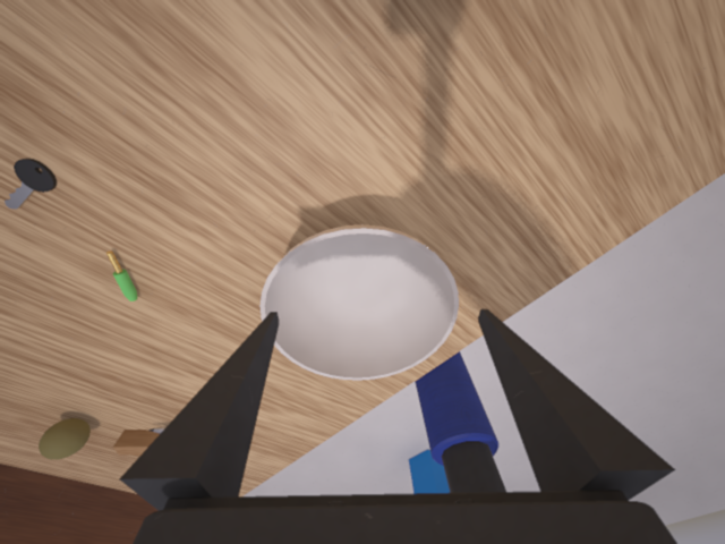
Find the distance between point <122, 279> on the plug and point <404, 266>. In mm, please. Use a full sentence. Going straight from point <122, 279> on the plug to point <404, 266> covers 221 millimetres.
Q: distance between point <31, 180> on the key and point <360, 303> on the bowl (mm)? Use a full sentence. Measured in 3D, the distance from point <31, 180> on the key to point <360, 303> on the bowl is 238 millimetres.
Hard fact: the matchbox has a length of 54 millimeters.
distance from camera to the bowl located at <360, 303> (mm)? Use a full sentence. Seen from the camera, the bowl located at <360, 303> lies at a depth of 245 millimetres.
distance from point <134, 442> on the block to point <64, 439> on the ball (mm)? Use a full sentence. Going straight from point <134, 442> on the block to point <64, 439> on the ball covers 63 millimetres.
